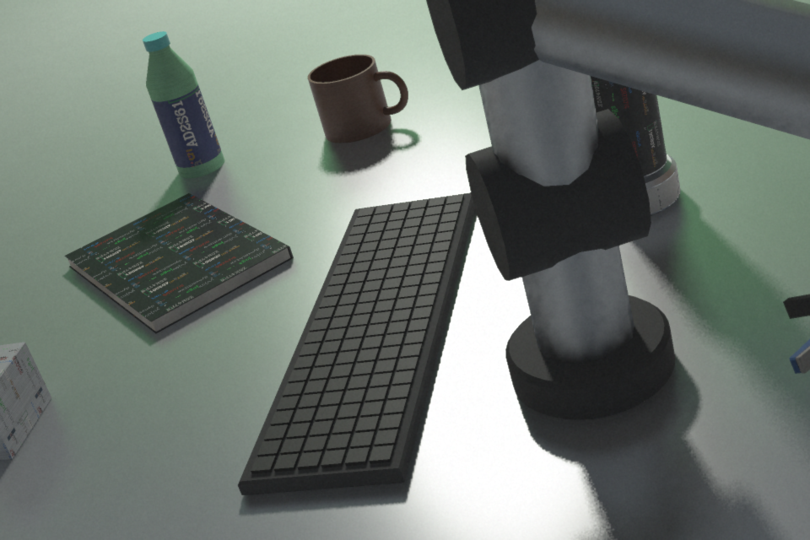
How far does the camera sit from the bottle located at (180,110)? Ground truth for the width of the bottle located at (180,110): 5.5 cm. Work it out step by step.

Physical size = 5.5 cm (as stated)
Endpoints: (156, 112), (201, 96)
Apparent size = √((201 - 156)² + (112 - 96)²) = 48 px
Focal length ≈ 1240 px
Depth = focal length · physical size / apparent size = 1240 · 5.5 / 48 = 142.1 cm
